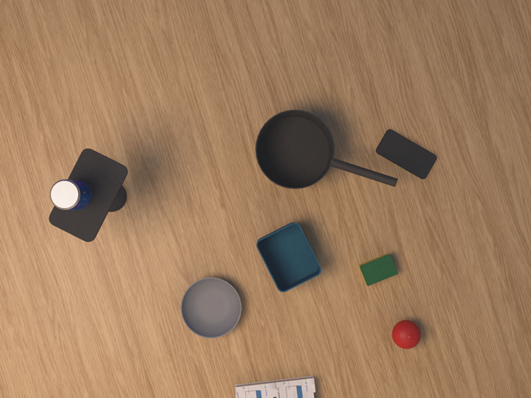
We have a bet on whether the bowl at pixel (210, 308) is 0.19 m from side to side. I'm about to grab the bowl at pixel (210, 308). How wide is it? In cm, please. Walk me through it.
Distance ≈ 213.6 cm
Endpoints: (180, 307), (241, 307)
Size in pixels = 241 - 180 = 61 px
Focal length ≈ 820 px
Actual size = distance * size in pixels / focal length = 213.6 * 61 / 820 = 15.9 cm
